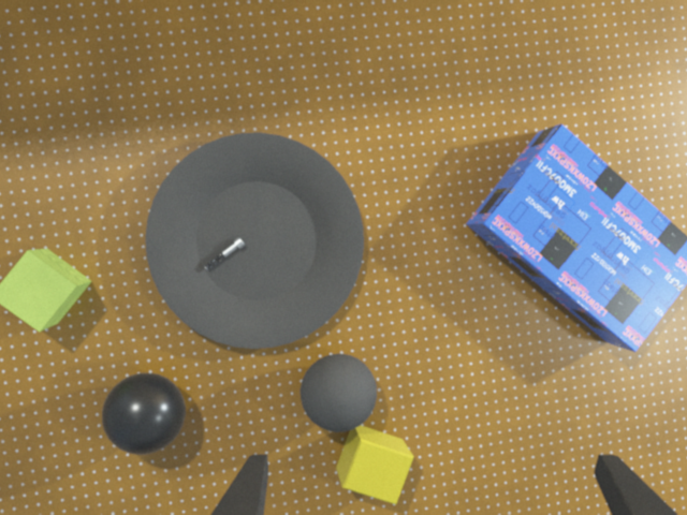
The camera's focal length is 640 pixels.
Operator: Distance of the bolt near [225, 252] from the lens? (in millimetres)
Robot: 476
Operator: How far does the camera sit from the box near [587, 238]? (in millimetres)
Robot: 479
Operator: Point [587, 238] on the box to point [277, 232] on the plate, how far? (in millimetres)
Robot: 234
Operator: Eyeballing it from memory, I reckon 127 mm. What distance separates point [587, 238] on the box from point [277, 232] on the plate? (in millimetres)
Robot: 234
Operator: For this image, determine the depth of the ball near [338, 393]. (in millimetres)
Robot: 445
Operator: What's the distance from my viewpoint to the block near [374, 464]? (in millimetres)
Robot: 466
